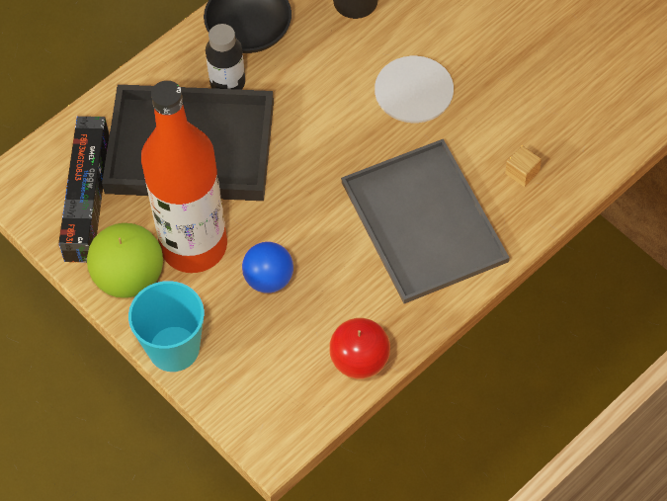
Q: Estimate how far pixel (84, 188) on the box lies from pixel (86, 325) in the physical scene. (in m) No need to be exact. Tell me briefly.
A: 0.8 meters
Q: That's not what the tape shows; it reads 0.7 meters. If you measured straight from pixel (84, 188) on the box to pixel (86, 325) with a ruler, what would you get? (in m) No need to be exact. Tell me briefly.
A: From what you told me, 0.7 meters.
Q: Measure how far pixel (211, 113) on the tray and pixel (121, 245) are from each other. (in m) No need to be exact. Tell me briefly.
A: 0.2 meters
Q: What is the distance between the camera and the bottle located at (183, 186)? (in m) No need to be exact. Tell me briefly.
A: 1.6 meters.
